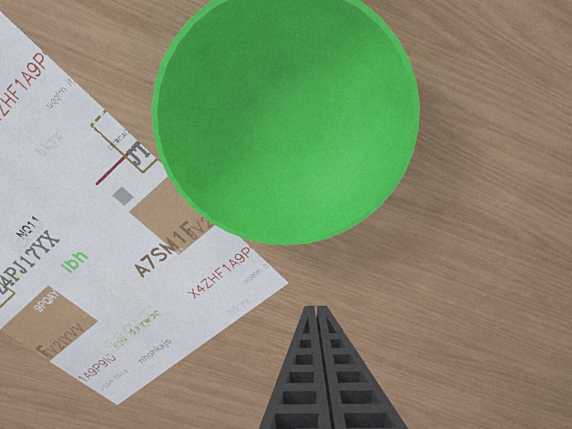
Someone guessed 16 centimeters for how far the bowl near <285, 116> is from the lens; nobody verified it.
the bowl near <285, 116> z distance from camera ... 26 centimeters
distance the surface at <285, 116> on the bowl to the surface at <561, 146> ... 19 centimeters
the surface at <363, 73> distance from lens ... 24 centimeters
